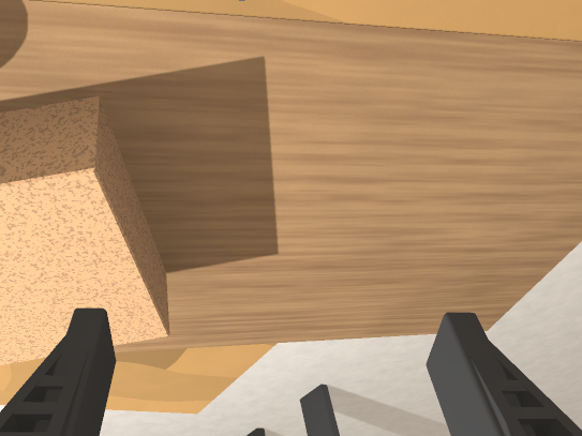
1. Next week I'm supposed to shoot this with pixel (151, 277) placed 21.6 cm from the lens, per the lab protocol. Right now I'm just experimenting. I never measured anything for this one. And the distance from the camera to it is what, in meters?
0.241 m
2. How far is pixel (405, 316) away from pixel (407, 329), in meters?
0.023 m
